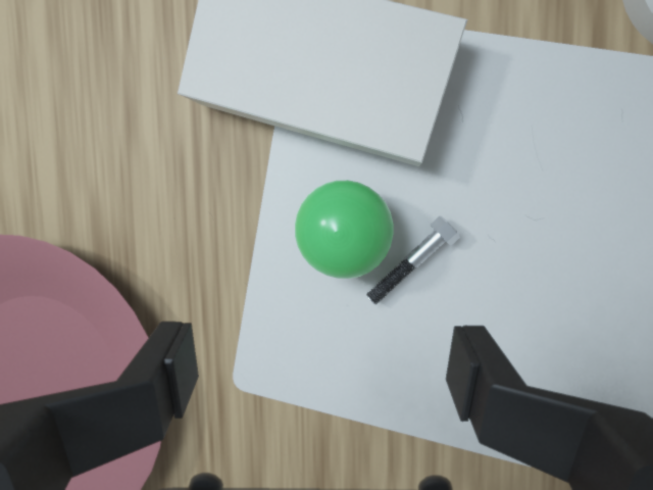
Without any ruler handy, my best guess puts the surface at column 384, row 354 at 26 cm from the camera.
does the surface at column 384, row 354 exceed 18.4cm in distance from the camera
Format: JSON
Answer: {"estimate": true}
